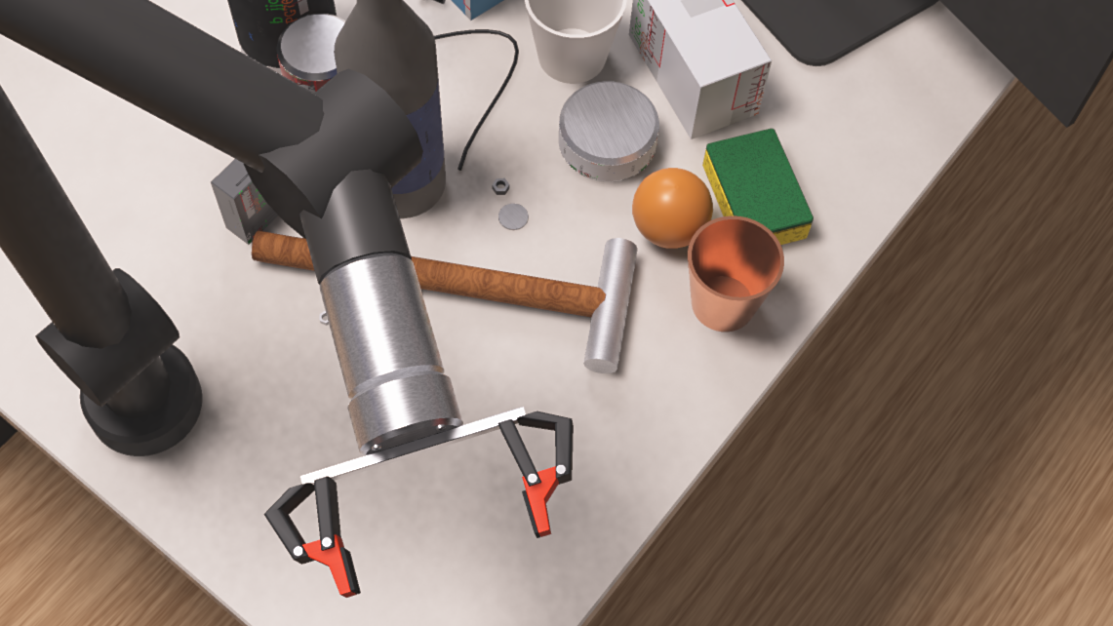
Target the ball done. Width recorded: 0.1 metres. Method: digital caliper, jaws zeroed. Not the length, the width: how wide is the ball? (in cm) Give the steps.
Real size ≈ 10.0 cm (your figure)
So the width is 10.0 cm.
